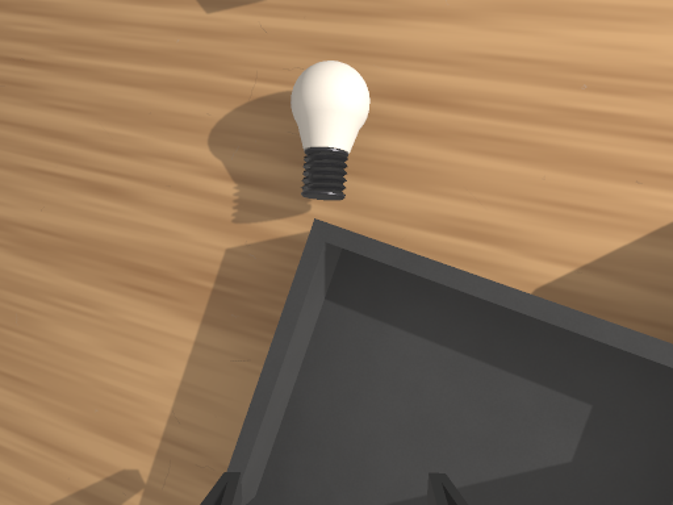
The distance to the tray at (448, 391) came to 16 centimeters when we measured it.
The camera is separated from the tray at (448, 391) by 16 centimeters.
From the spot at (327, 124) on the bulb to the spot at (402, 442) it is 9.9 centimeters.
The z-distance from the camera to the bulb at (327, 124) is 15.6 centimeters.
